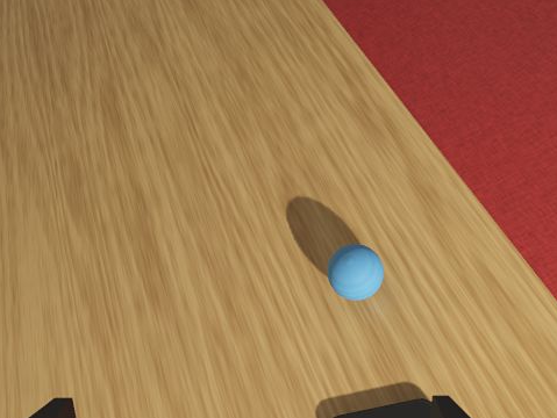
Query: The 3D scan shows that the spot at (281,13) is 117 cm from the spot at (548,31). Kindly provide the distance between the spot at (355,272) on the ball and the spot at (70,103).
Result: roughly 43 cm
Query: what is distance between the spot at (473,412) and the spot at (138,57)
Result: roughly 51 cm
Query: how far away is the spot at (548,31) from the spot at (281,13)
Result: 117 cm
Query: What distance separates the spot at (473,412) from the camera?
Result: roughly 31 cm
